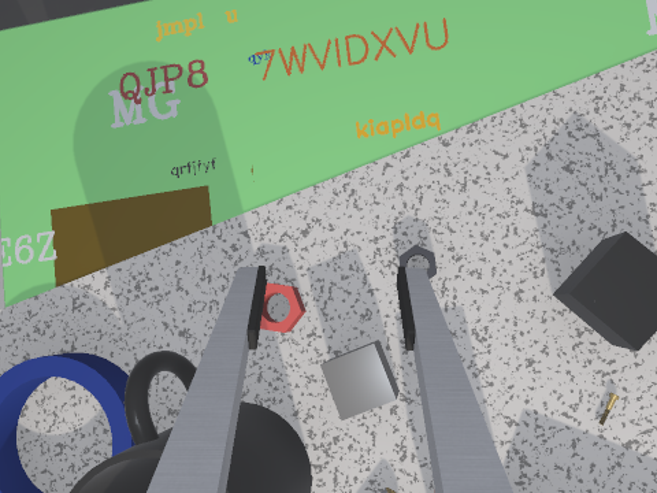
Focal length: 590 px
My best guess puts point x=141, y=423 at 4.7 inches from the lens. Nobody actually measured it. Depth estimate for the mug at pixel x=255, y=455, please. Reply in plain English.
10.5 inches, roughly.
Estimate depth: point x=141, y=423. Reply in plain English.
9.8 inches.
